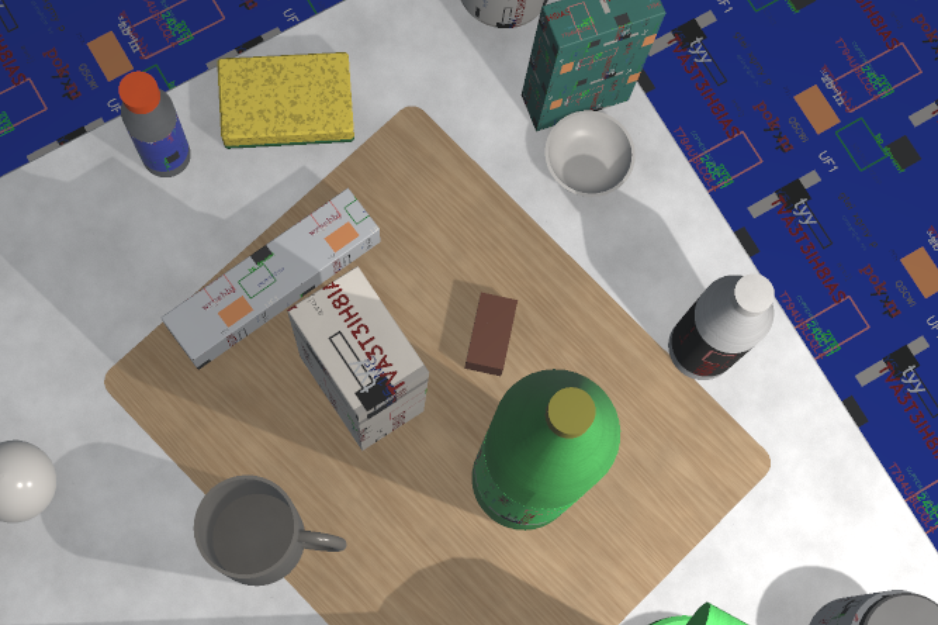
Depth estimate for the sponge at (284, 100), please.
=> about 1.183m
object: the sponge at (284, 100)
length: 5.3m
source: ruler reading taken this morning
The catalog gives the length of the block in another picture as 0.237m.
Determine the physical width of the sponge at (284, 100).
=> about 0.08m
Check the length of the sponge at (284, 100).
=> About 0.113m, going by the photo. Is 5.3m a typo?
